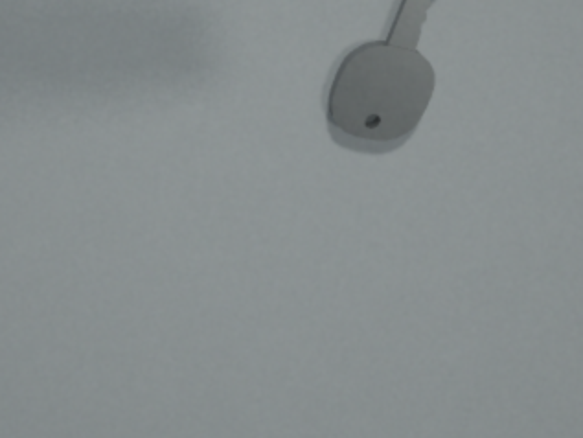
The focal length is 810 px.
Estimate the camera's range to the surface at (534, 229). 235 mm
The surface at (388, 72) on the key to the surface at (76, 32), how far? 73 mm
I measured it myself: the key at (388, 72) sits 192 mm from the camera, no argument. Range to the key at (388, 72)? 192 mm
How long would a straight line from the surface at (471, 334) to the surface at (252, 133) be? 103 mm
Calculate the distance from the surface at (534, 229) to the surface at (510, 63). 55 mm
